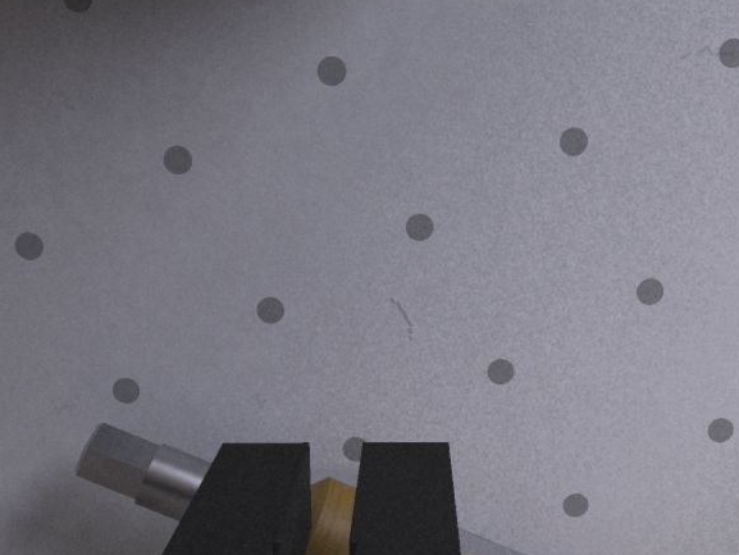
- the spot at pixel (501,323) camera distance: 133 millimetres
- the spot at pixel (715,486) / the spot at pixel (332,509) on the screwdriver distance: 67 millimetres
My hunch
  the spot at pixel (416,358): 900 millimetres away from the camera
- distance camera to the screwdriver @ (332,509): 124 millimetres
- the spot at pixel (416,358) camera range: 135 millimetres
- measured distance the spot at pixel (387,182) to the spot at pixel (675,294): 51 millimetres
